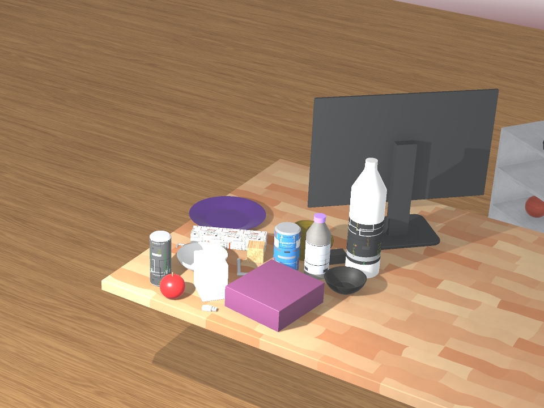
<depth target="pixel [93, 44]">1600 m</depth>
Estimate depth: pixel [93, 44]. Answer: 1600 m can't be right. It looks like about 6.25 m.
